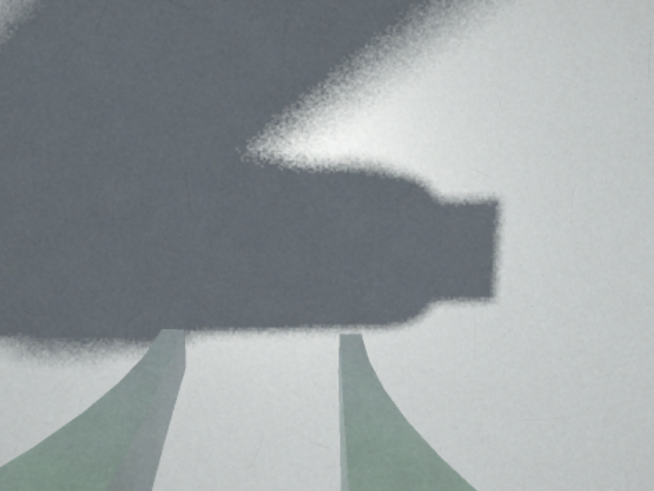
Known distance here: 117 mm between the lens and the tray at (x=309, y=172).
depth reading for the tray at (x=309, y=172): 117 mm
